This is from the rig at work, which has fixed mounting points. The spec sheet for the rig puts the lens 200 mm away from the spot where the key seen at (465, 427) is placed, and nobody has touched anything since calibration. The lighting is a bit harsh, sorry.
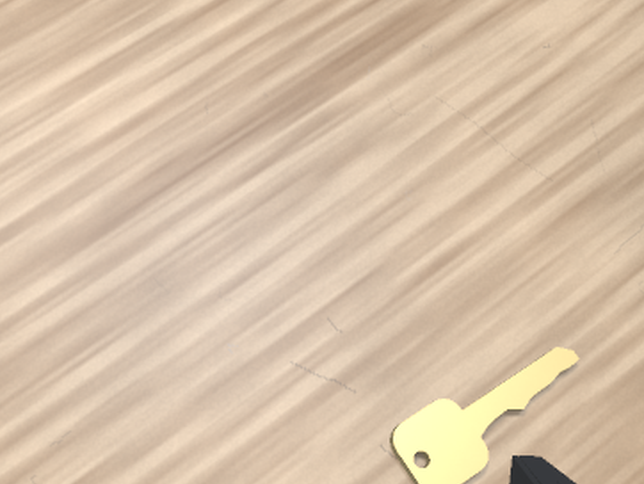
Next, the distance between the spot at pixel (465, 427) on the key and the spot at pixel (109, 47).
roughly 141 mm
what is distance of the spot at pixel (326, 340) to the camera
roughly 206 mm
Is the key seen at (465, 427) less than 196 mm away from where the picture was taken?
no
